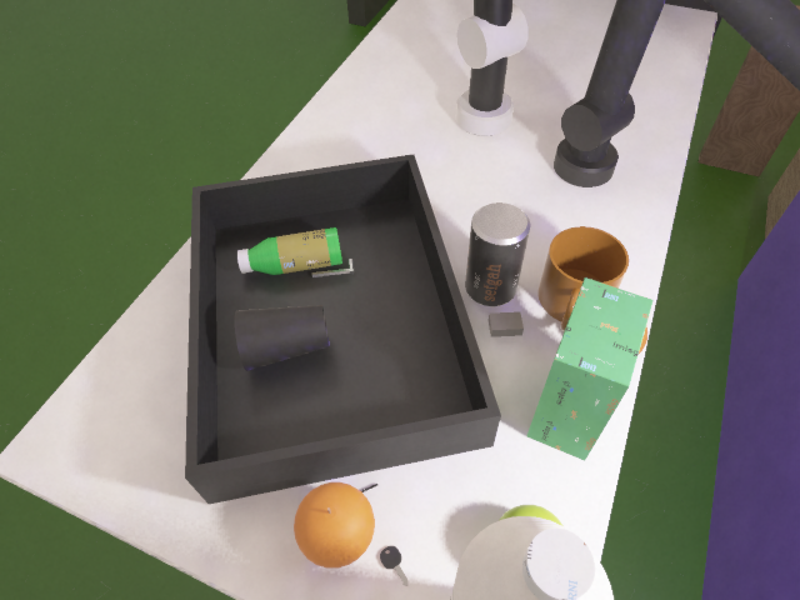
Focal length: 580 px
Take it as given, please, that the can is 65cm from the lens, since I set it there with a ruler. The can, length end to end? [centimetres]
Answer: roughly 13.1cm
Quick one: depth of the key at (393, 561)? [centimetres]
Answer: roughly 55.3cm
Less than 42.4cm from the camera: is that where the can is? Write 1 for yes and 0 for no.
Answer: 0
